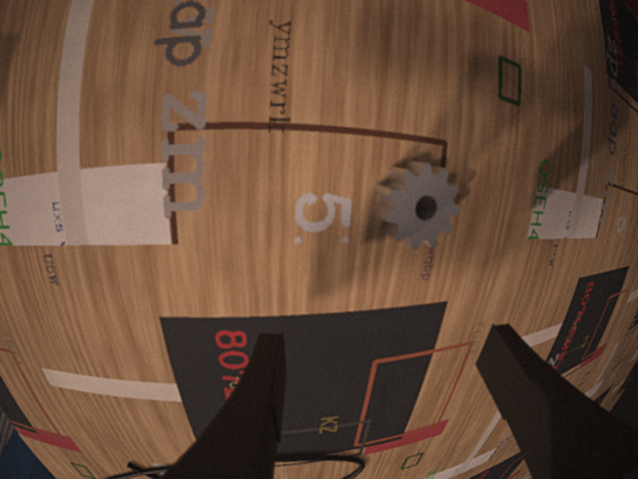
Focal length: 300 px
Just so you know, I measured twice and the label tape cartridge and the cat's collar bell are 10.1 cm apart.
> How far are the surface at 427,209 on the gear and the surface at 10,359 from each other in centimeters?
About 22.3 cm.
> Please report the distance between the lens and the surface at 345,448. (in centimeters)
About 15.4 cm.
